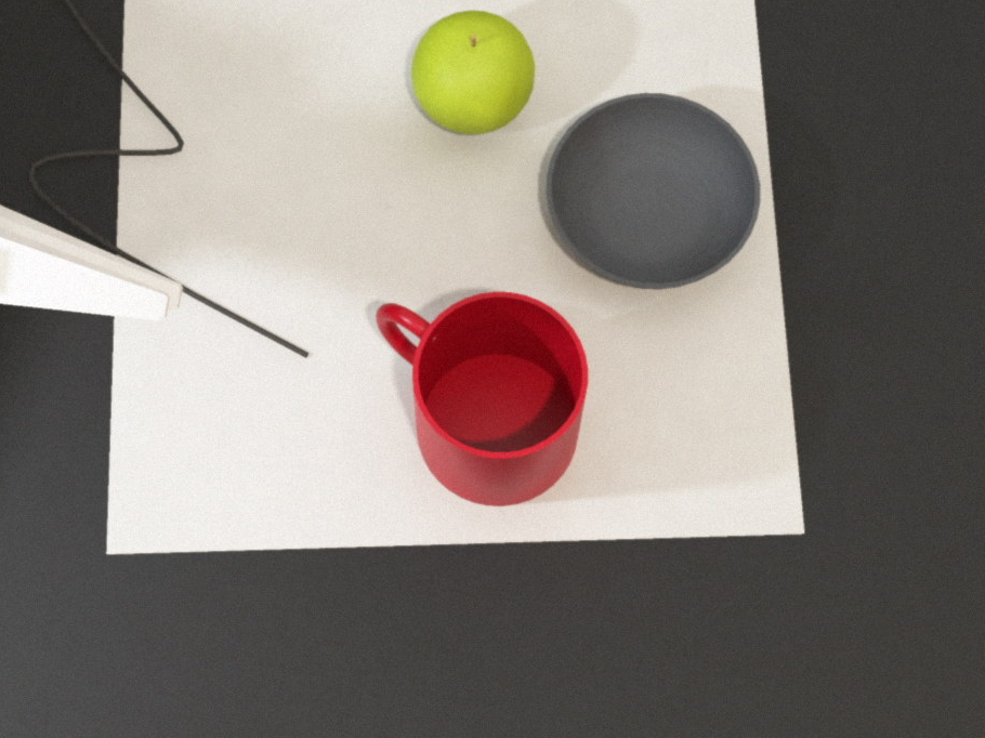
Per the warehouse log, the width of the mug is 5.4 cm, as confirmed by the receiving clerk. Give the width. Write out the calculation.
Actual span ≈ 5.4 cm (as stated)
So the width is 5.4 cm.
